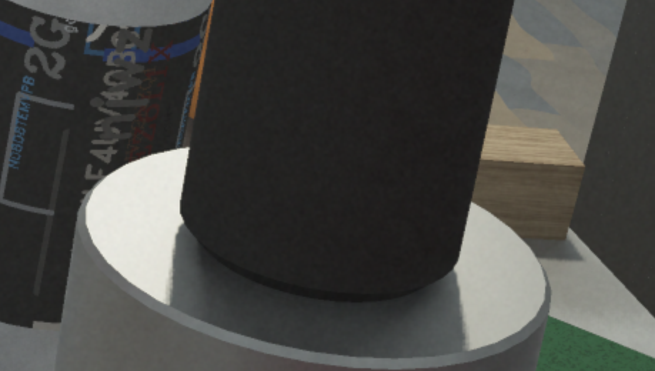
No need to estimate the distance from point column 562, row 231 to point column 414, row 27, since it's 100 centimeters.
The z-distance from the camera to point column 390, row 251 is 49.1 centimeters.
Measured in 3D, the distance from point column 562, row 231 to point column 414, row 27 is 100 centimeters.
